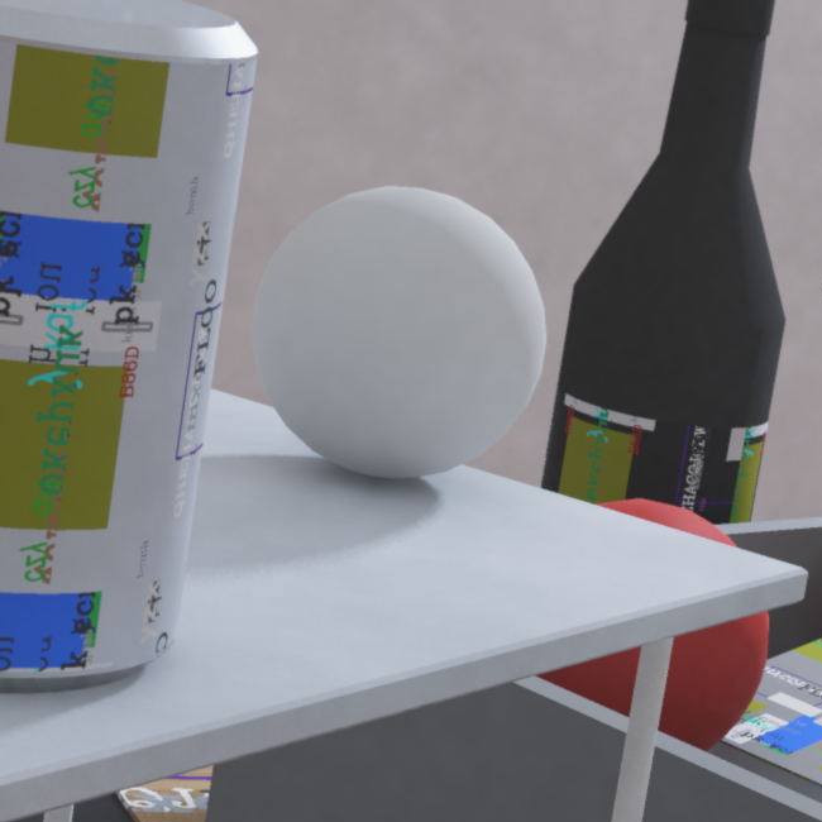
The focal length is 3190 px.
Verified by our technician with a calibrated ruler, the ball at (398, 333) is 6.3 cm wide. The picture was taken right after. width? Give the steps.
Actual size ≈ 6.3 cm (your figure)
Answer: 6.3 cm
